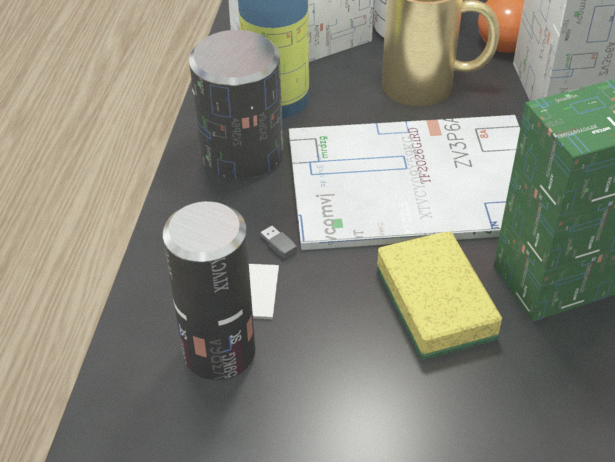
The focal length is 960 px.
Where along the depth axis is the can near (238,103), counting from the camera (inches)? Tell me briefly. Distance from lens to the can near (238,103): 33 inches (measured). It's 33 inches away.
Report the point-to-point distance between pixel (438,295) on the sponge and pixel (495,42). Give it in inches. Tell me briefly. It comes to 12.2 inches.
